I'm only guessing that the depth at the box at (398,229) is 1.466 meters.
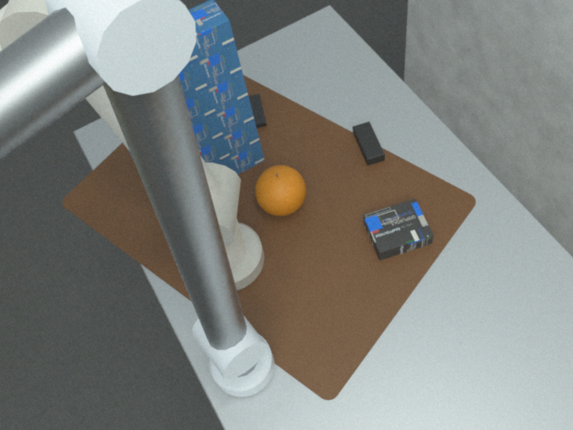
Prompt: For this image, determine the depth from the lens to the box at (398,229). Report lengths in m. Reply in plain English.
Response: Depth: 0.993 meters.

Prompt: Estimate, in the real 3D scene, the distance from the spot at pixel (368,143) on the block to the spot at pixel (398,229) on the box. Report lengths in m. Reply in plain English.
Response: 0.179 meters or so.

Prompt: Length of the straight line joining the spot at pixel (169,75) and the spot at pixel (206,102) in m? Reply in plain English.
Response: Roughly 0.536 meters.

